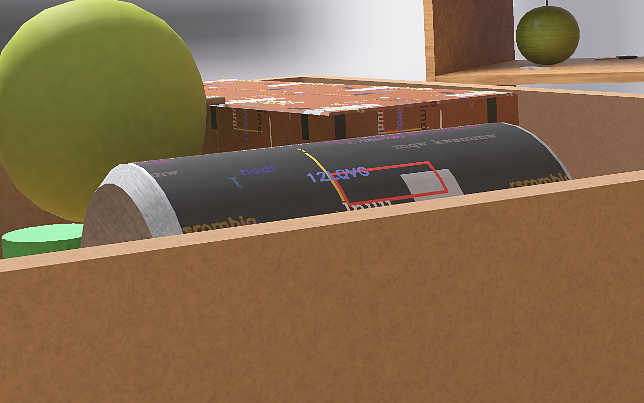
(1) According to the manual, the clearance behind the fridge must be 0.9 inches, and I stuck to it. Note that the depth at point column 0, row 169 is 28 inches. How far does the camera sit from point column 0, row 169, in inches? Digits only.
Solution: 28
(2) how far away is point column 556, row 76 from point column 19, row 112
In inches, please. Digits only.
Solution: 59.4
